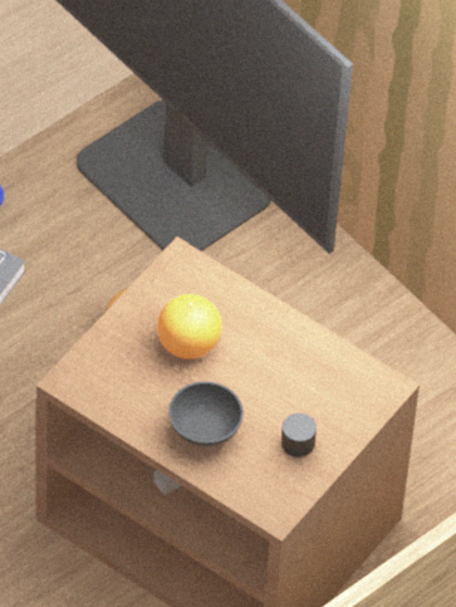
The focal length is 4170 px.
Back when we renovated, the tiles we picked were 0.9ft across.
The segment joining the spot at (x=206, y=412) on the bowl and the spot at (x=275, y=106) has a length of 1.4ft.
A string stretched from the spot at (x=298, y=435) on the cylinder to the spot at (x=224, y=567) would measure 0.7ft.
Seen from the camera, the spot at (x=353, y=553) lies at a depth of 16.3ft.
